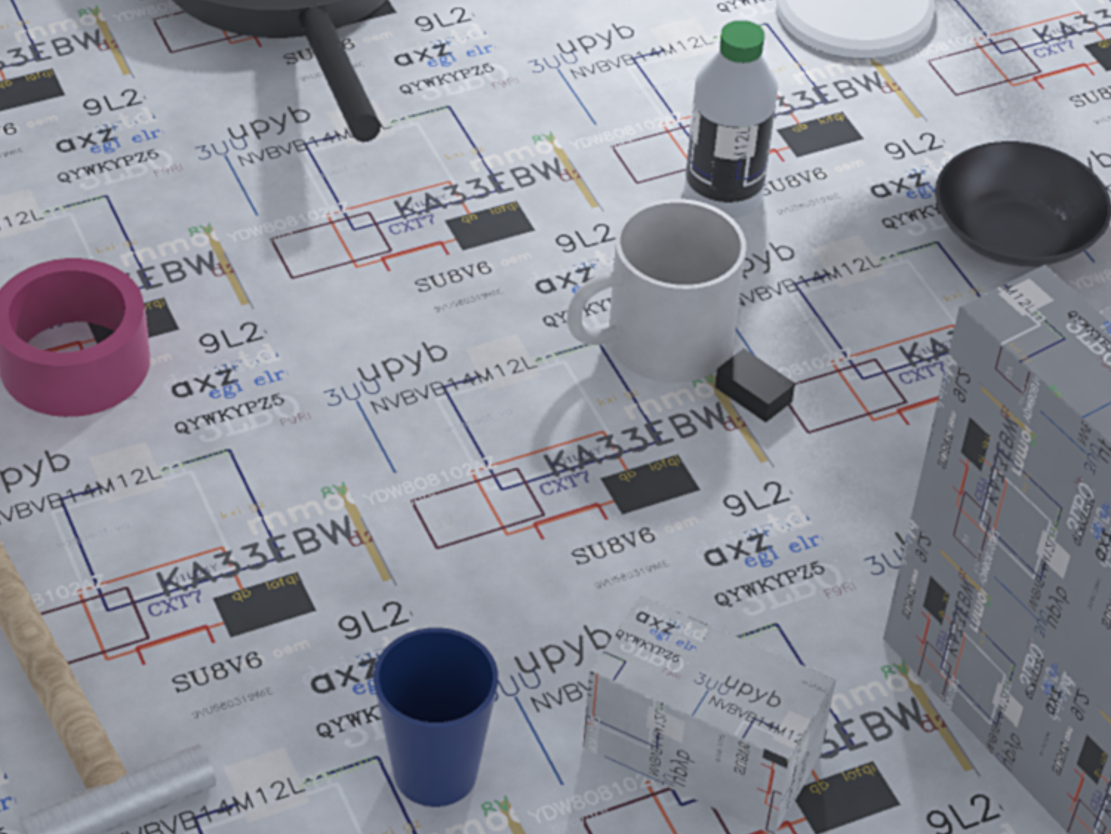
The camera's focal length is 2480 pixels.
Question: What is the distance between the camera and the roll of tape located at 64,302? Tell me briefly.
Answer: Its depth is about 1.66 meters.

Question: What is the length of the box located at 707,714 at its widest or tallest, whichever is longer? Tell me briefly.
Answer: Looks like 0.14 meters.

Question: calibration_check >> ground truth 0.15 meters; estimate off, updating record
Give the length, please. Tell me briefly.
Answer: 0.15 meters.

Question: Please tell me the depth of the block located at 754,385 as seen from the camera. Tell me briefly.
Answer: 1.77 meters from the camera.

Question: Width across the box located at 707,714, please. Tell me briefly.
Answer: 0.1 meters wide.

